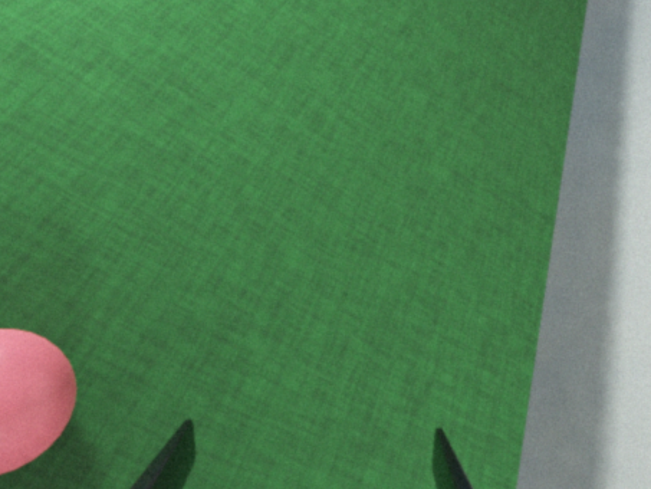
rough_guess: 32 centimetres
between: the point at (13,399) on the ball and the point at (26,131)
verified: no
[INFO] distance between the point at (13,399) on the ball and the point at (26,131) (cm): 18.8
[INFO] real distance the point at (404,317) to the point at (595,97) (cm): 76.7
